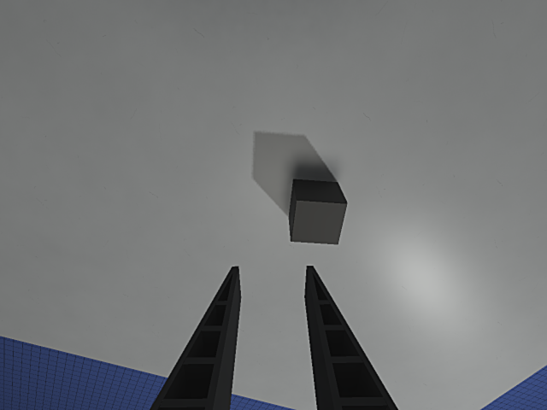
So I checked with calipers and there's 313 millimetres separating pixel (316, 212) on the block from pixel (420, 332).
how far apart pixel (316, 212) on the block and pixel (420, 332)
313 millimetres
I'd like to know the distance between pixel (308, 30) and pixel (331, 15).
22 millimetres
